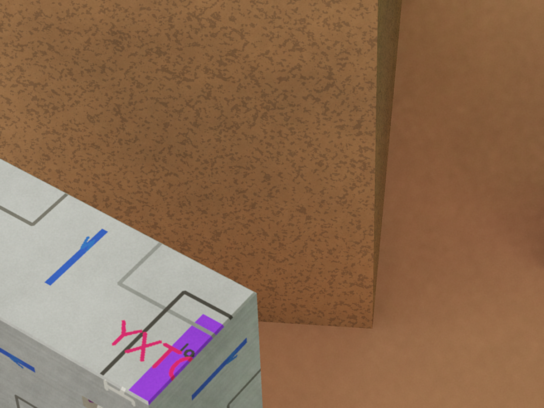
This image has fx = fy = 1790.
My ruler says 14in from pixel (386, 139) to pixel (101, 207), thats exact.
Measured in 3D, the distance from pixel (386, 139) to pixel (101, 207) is 14in.
